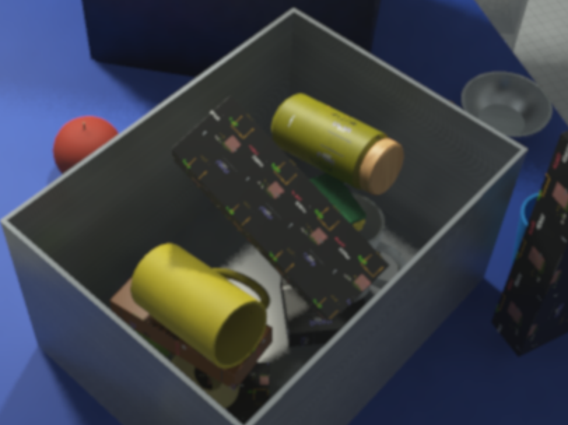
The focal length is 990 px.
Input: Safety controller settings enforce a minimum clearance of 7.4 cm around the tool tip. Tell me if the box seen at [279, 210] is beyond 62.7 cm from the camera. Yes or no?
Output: Yes.
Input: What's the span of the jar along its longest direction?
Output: Around 13.7 cm.
